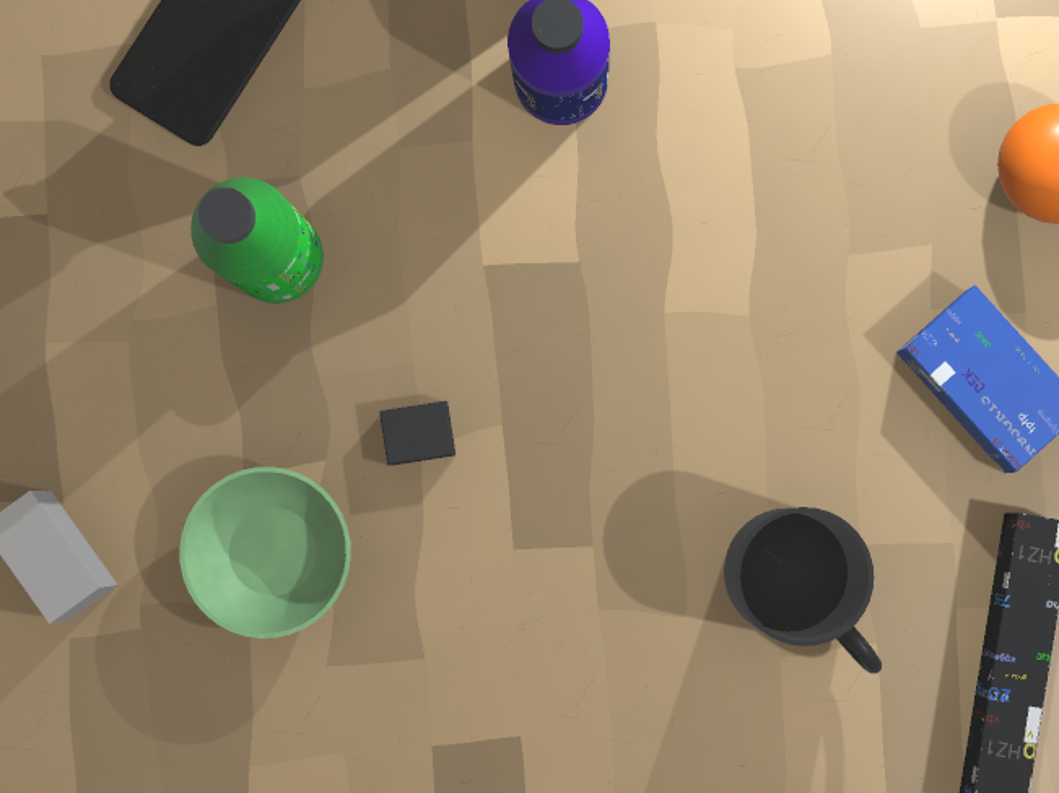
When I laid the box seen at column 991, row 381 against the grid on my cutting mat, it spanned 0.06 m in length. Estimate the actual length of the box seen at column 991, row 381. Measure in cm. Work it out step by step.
Actual size = 6.0 cm, as given
No estimate is needed, so the answer is 6.0 cm.
